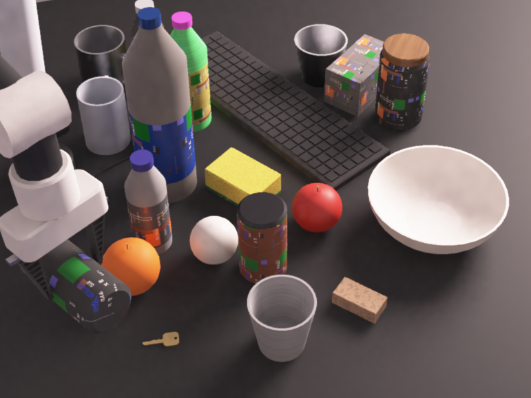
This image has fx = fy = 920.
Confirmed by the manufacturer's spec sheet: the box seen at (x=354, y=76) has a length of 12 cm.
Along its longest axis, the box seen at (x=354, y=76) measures 12 cm.
